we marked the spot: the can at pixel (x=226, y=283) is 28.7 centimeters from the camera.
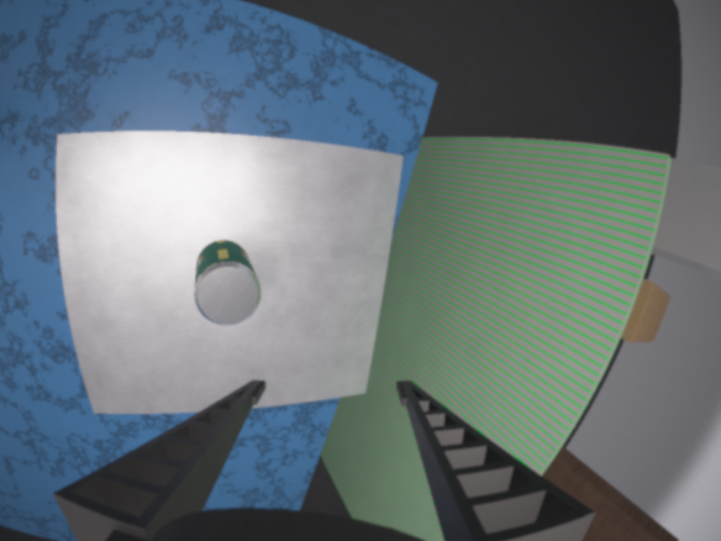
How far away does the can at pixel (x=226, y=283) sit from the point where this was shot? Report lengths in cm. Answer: 28.7 centimeters
